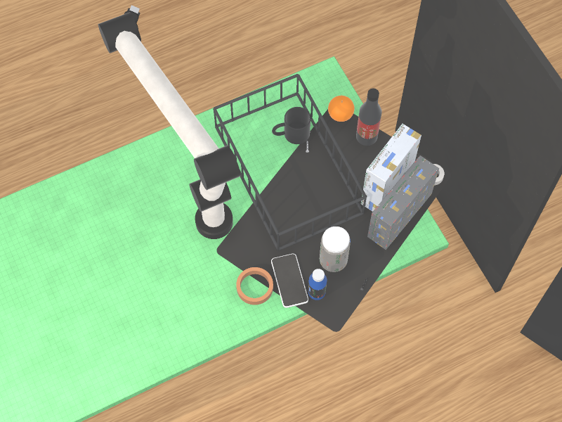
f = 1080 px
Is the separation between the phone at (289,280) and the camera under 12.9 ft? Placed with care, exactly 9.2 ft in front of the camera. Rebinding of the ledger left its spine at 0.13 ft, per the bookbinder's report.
yes

